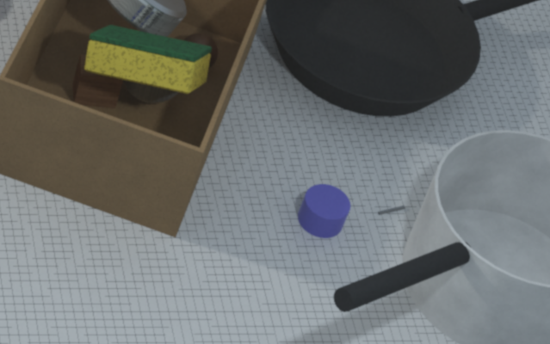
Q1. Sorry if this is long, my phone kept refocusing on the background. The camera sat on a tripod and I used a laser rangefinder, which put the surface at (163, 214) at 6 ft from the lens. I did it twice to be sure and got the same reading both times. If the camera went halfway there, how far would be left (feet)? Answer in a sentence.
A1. Going by the figure you gave, it's 3 ft.

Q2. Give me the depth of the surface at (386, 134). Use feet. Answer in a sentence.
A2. The surface at (386, 134) is at a depth of 7 ft.

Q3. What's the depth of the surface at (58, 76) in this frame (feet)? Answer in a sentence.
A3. The camera is separated from the surface at (58, 76) by 6 ft.

